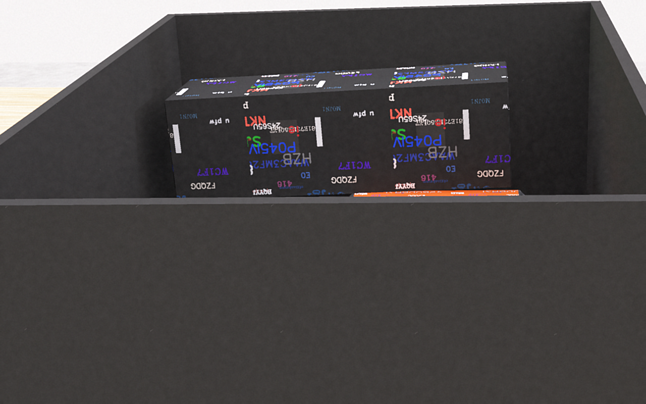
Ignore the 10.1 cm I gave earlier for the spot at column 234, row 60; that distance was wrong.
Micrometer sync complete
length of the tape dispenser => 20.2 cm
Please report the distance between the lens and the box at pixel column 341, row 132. Around 70.1 cm
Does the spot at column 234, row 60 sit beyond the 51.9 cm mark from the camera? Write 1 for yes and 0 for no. 1
